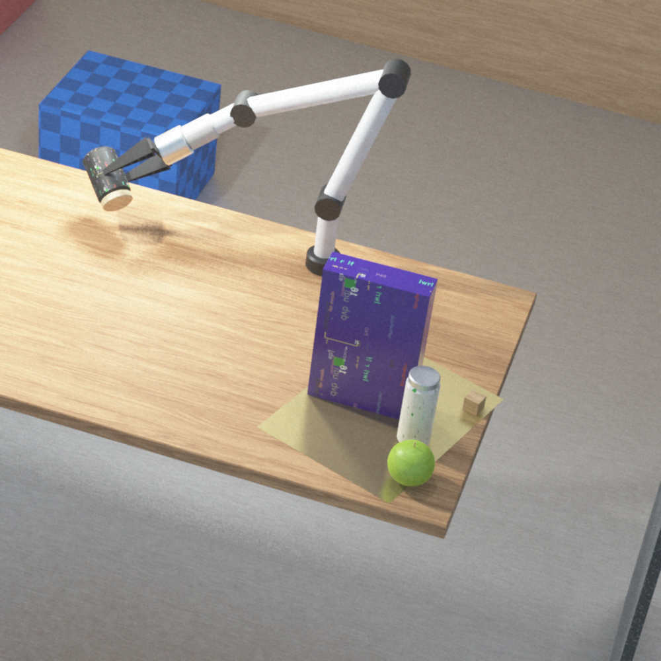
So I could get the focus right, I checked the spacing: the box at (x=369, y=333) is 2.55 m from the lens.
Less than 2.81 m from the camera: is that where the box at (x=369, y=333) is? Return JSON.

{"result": true}

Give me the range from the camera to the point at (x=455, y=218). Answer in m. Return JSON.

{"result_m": 4.16}

